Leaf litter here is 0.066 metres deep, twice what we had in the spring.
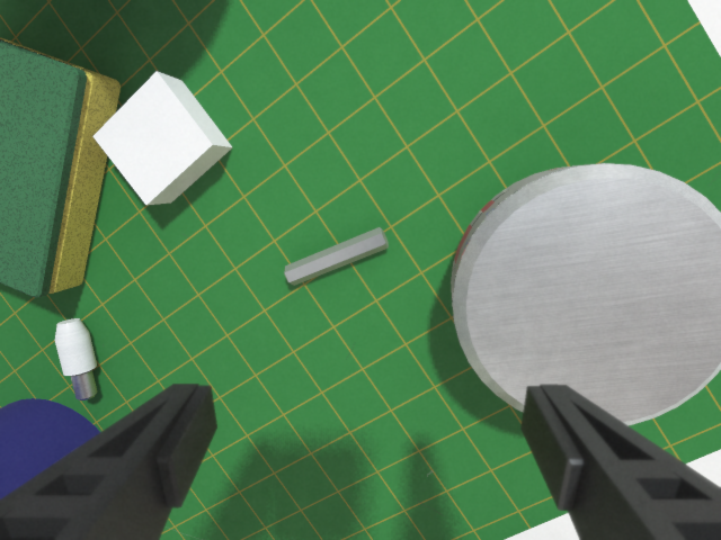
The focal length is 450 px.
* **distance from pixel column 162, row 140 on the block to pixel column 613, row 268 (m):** 0.16
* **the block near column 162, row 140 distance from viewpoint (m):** 0.168
